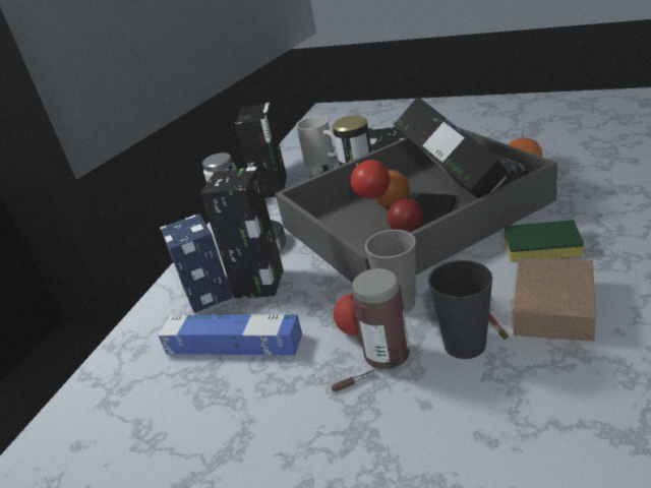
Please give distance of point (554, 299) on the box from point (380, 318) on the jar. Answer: 240 mm.
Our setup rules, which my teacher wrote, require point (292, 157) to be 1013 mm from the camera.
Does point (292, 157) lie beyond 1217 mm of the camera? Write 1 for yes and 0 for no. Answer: 1
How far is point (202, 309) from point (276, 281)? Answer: 128 mm.
